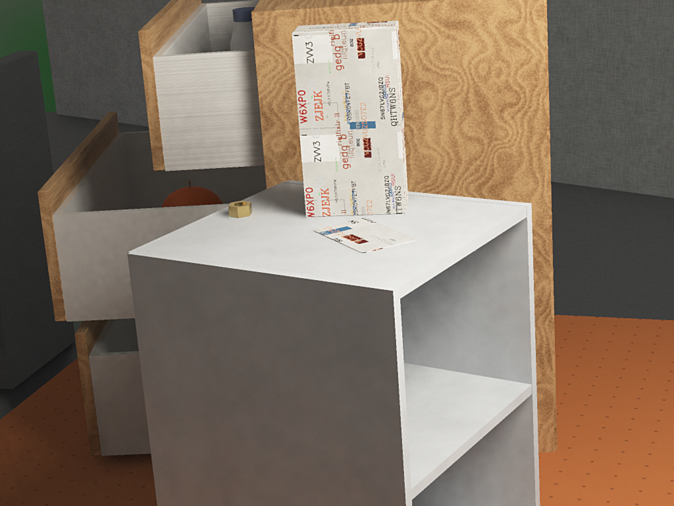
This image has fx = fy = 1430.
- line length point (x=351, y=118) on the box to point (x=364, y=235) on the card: 108 mm
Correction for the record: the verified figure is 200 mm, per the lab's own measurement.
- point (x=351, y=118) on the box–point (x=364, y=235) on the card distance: 200 mm
